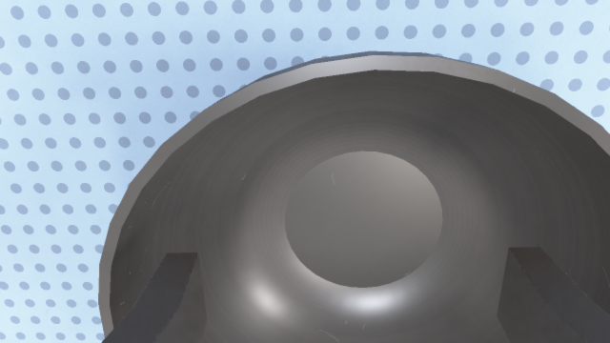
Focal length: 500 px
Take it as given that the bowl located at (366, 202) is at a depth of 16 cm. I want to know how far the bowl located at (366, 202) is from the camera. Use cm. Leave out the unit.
16
